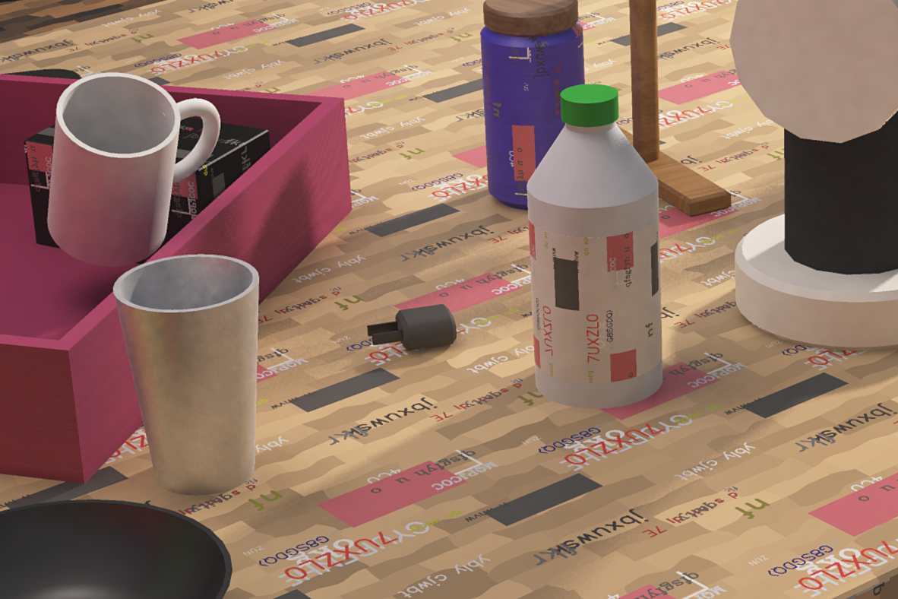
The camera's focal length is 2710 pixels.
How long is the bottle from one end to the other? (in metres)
0.17

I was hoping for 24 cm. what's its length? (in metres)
0.17

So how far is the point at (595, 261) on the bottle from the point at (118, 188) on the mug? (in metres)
0.28

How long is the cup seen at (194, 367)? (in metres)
0.12

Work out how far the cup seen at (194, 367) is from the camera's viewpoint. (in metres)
1.33

